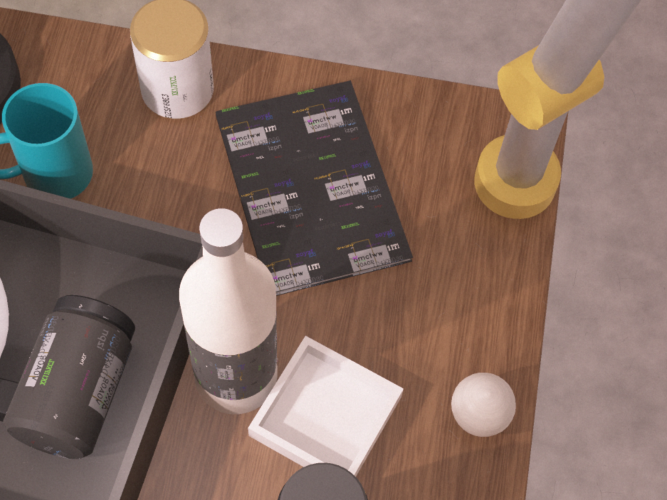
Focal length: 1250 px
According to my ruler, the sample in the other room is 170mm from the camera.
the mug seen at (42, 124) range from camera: 1211mm.
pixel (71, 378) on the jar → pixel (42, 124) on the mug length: 284mm.
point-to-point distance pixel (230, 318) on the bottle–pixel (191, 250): 205mm.
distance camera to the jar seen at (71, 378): 1056mm.
